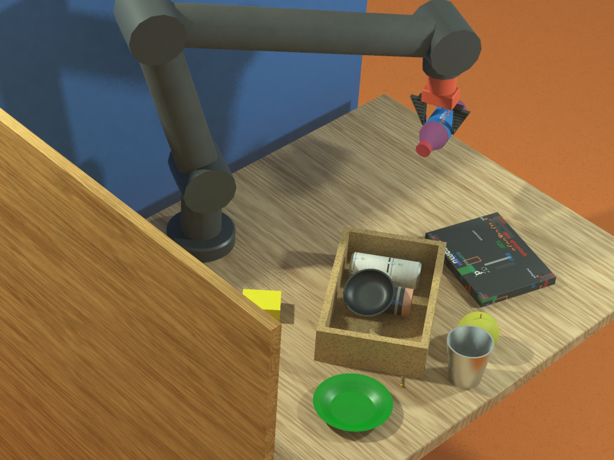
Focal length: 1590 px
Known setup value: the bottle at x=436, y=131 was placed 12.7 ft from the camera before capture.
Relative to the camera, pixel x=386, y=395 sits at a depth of 11.5 ft.
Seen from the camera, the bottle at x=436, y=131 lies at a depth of 12.7 ft.
